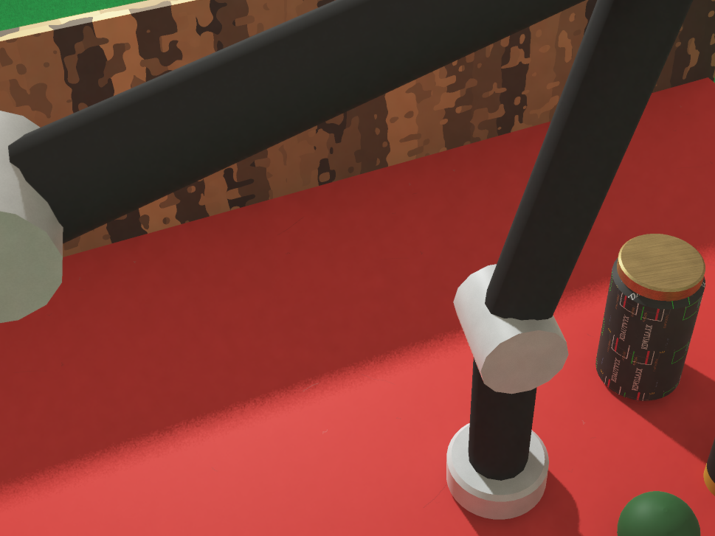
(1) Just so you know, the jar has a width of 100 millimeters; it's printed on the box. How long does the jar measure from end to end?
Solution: ~204 millimeters
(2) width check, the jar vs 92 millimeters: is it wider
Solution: yes
